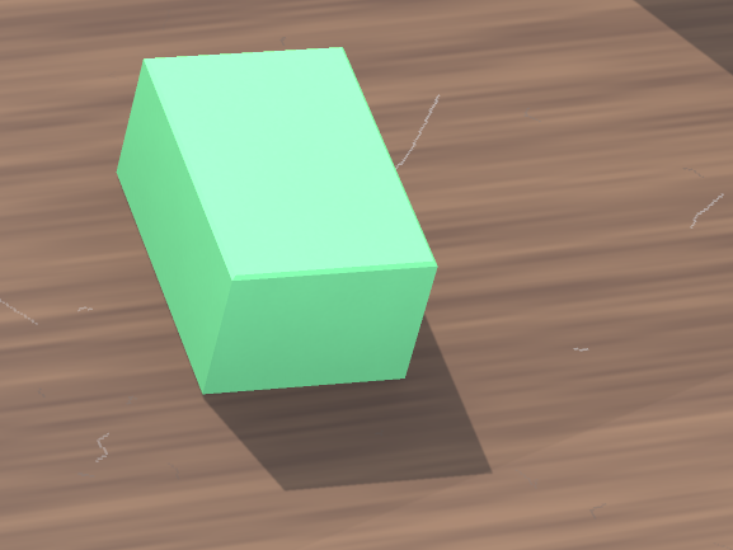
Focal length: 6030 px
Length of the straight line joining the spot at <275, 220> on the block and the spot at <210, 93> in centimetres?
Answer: 2.6
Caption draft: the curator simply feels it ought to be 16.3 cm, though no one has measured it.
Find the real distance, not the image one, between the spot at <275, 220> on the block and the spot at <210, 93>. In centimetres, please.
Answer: 2.6
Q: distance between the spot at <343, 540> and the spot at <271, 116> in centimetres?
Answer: 6.5
